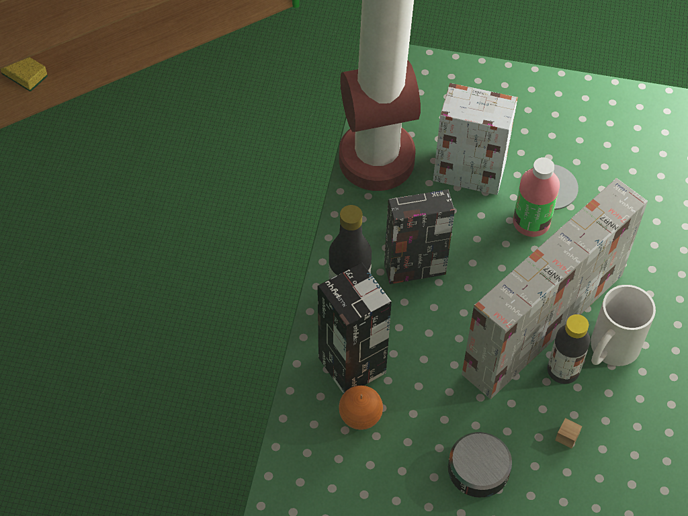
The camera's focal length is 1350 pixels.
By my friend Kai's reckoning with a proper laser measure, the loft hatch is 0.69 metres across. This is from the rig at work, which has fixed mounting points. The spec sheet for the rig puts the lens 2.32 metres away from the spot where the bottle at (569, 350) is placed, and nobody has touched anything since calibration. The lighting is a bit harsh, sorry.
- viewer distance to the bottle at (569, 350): 2.32 metres.
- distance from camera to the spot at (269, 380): 3.43 metres.
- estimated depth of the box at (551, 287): 2.24 metres.
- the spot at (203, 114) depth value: 3.89 metres.
